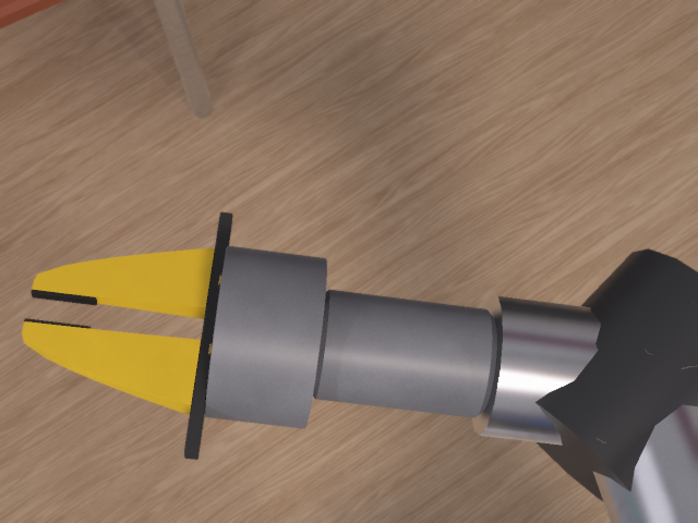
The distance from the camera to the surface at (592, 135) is 1572 mm.
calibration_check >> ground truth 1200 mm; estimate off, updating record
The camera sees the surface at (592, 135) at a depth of 1200 mm.
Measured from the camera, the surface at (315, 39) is 1225 mm away.
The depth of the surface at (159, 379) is 396 mm.
